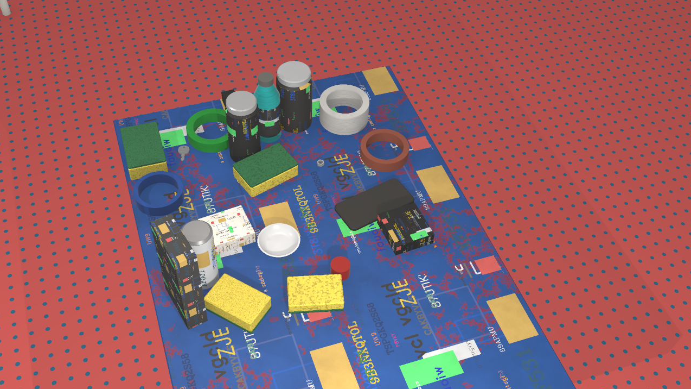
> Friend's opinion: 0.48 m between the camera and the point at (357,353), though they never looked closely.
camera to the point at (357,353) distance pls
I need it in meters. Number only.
1.32
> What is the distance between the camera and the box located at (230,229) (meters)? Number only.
1.44
